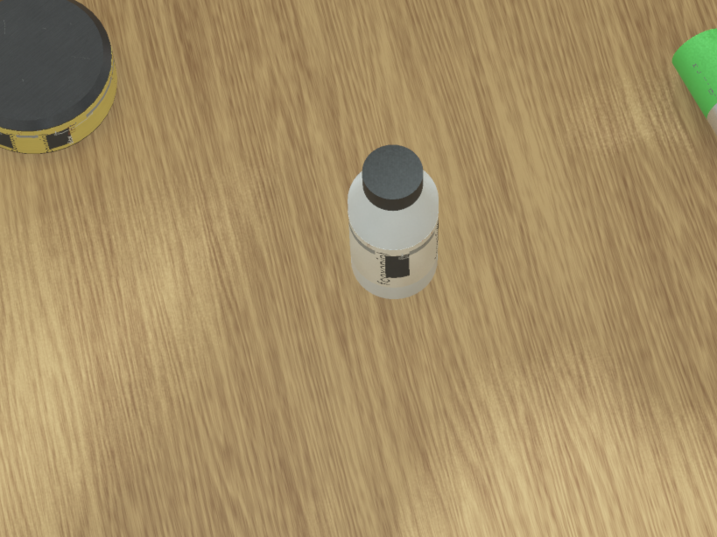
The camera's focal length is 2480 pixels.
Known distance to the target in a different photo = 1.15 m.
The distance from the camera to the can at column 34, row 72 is 1.32 m.
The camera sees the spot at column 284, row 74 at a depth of 1.35 m.
